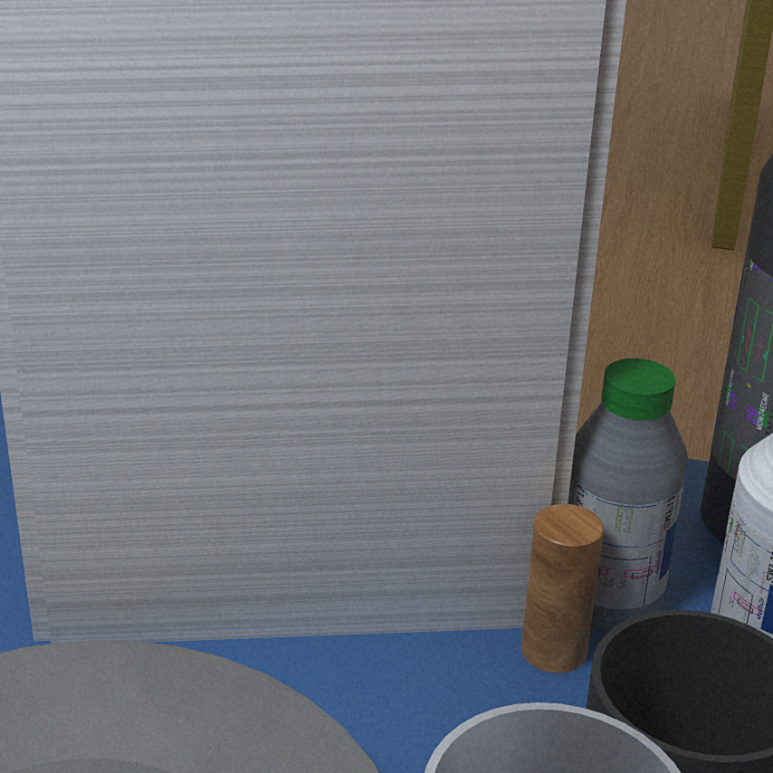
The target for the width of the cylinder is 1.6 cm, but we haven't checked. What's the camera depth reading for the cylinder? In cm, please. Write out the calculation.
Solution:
Physical size ≈ 2.9 cm
Endpoints: (528, 584), (595, 592)
Apparent size = √((595 - 528)² + (592 - 584)²) = 67 px
Focal length ≈ 1440 px
Distance = focal length × physical size / apparent size = 1440 × 2.9 / 67 = 62.3 cm
